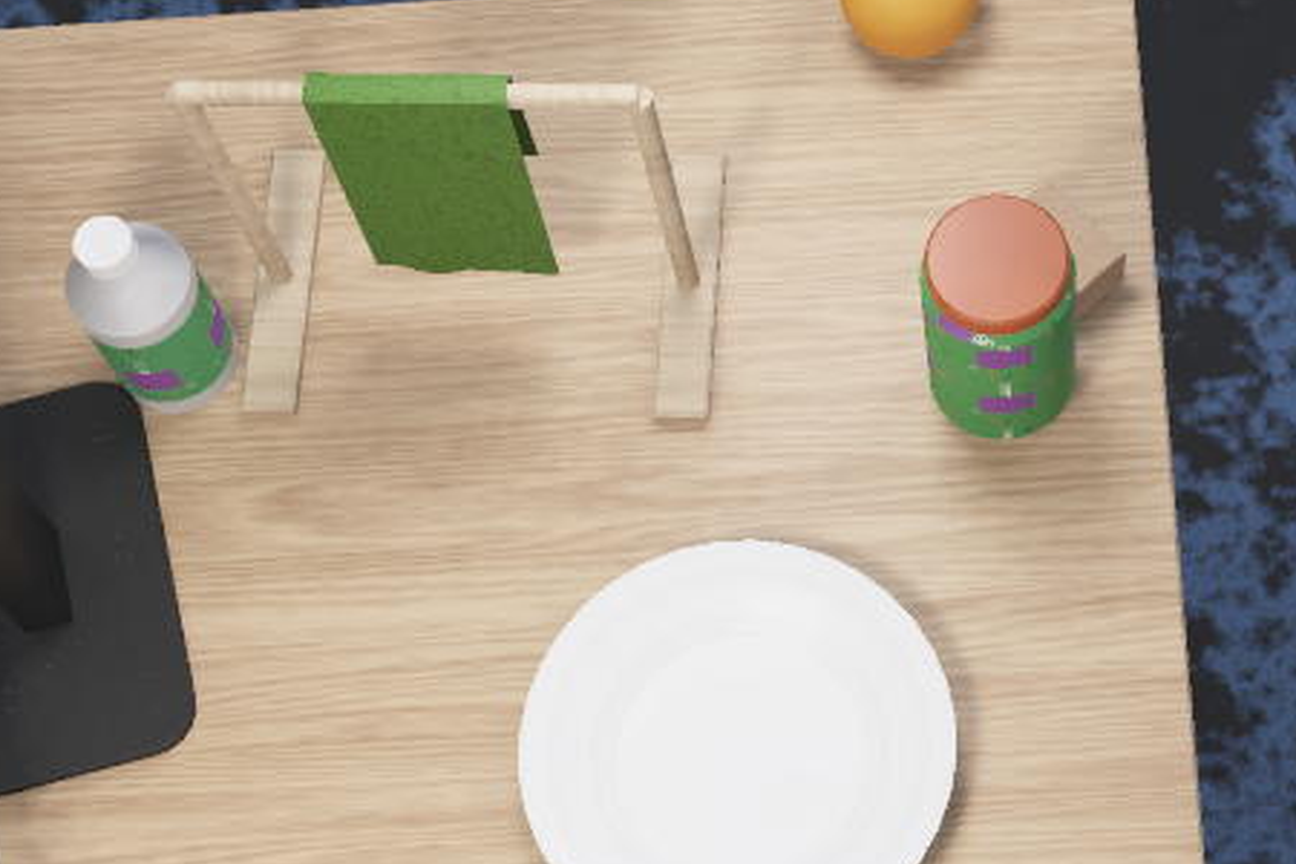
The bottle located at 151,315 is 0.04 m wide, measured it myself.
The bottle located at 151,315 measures 0.04 m across.
